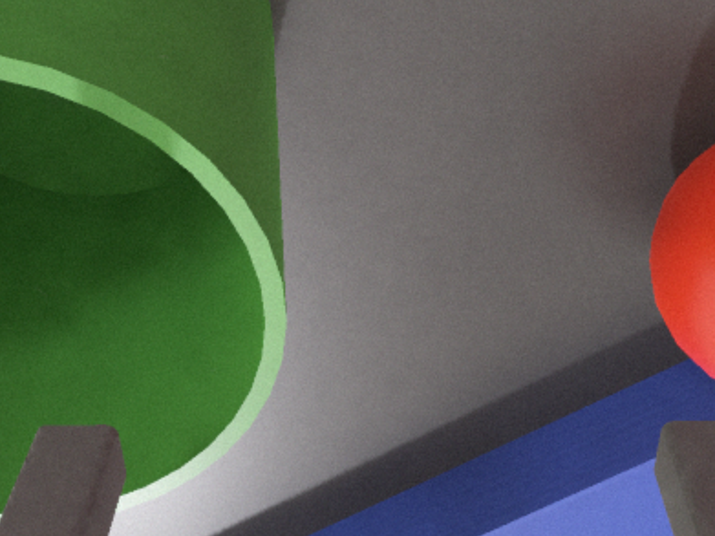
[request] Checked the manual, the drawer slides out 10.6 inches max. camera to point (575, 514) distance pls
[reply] 12.9 inches from the camera.
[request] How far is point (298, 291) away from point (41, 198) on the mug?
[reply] They're about 2.7 inches apart.
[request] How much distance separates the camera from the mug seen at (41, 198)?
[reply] I'd say 9.2 inches.
